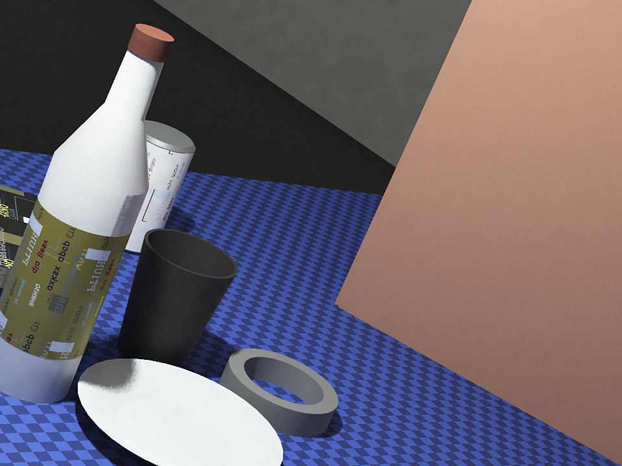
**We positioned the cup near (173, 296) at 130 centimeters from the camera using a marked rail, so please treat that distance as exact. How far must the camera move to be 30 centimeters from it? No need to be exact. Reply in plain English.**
That would be 100 centimeters.

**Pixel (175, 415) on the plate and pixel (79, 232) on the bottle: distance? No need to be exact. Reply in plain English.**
Straight line: 20 centimeters.

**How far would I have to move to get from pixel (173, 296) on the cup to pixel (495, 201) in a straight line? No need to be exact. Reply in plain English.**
41 centimeters

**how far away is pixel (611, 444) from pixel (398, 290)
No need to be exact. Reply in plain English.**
It comes to 27 centimeters.

